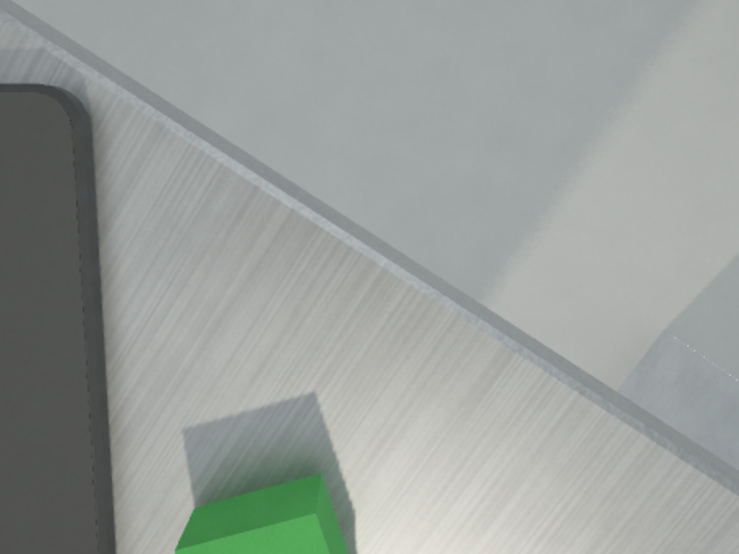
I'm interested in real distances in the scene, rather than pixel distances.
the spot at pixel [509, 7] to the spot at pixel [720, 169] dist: 379 mm.
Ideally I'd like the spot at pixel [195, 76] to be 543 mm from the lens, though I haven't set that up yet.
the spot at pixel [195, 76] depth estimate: 1063 mm.
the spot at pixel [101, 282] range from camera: 177 mm.
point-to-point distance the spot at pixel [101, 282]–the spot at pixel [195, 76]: 951 mm.
